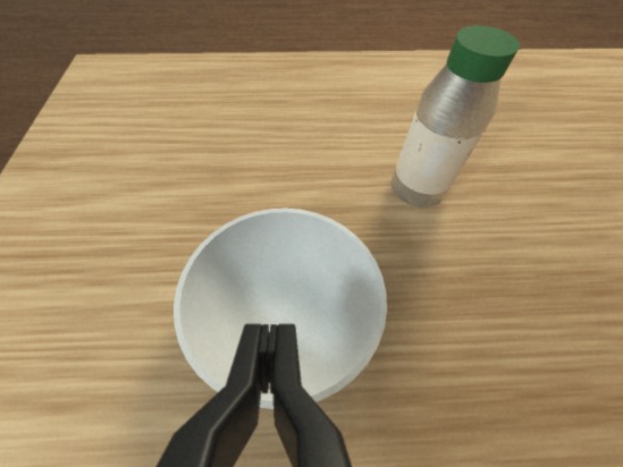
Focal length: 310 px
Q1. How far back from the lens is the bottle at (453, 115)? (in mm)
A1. I'd say 176 millimetres.

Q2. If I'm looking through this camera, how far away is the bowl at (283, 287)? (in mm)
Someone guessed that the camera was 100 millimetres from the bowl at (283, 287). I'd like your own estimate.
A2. 193 millimetres or so.

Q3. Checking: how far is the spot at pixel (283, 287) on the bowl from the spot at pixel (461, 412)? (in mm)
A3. I'd say 117 millimetres.

